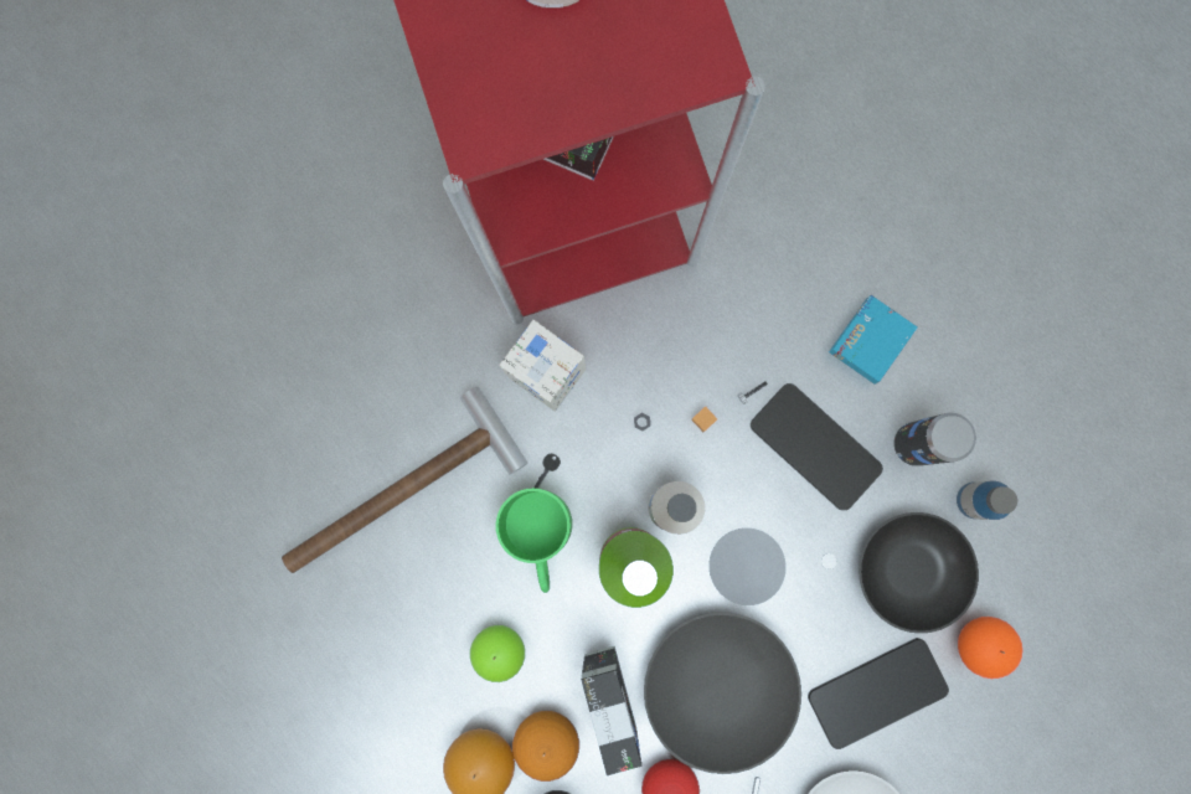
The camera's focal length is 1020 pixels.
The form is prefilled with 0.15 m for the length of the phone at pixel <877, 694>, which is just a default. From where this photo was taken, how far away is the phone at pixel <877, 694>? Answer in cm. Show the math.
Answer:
Actual size ≈ 15.2 cm
Opposite edges: (819, 722), (935, 664)
Apparent size = √((935 − 819)² + (722 − 664)²) = 130 px
Depth = focal length × actual size ÷ apparent size = 1020 × 15.2 ÷ 130 = 119.3 cm
